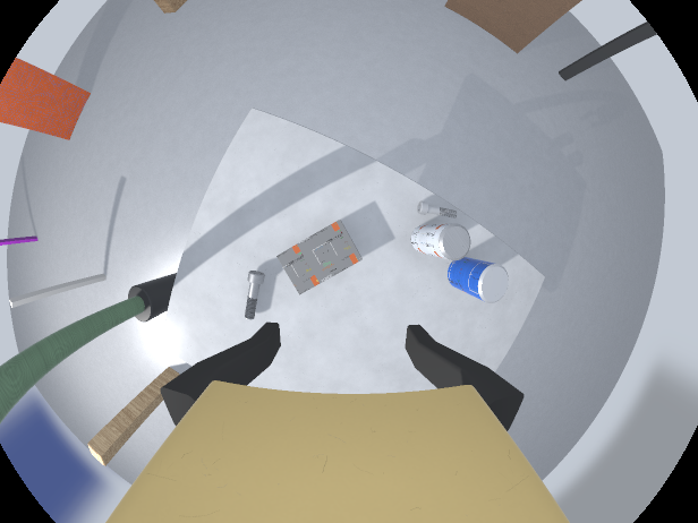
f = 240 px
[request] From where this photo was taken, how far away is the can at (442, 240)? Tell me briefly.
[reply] Depth: 12.4 inches.
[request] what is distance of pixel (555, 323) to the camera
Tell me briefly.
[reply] Somewhere near 50.9 inches.
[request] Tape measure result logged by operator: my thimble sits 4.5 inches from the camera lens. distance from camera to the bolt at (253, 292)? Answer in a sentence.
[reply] I'd say 16.3 inches.
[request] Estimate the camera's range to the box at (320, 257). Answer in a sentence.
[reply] That's 15.8 inches.
